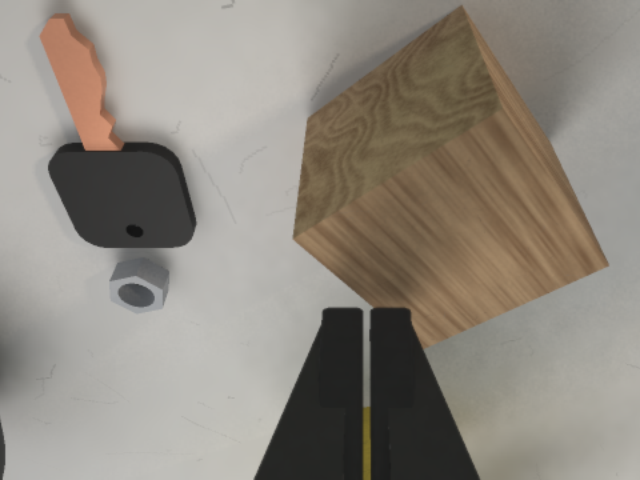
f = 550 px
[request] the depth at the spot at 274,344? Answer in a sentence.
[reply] The depth of the spot at 274,344 is 165mm.
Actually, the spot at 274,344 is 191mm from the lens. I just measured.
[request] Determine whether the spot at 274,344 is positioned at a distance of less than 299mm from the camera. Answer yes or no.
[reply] yes
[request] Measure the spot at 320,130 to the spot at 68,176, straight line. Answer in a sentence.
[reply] A string stretched from the spot at 320,130 to the spot at 68,176 would measure 66mm.
